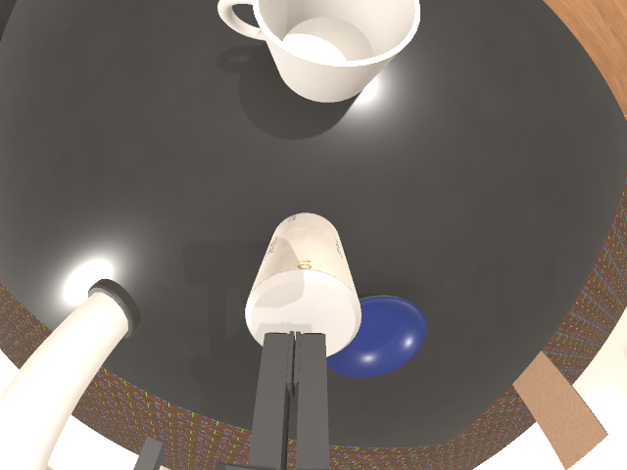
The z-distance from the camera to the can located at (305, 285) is 12.5 cm.
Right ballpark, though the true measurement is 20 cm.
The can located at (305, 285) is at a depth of 20 cm.
